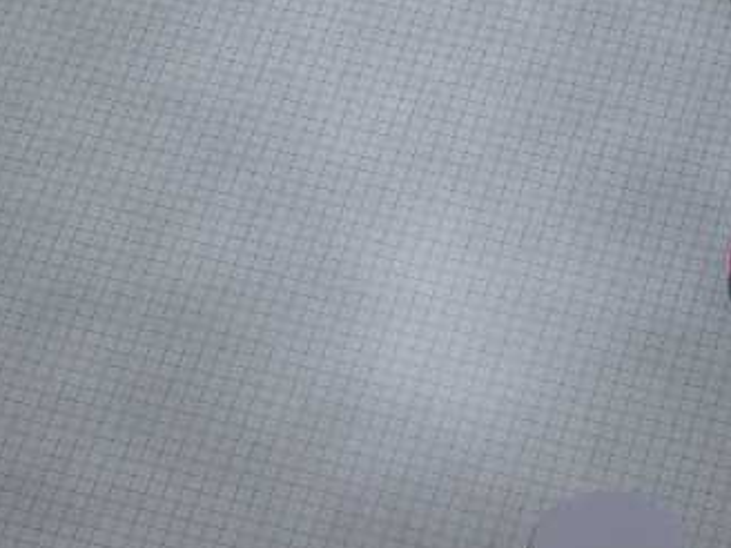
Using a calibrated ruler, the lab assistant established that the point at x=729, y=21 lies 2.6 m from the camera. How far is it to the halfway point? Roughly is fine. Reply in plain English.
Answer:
Going by the figure you gave, it's 1.3 m.
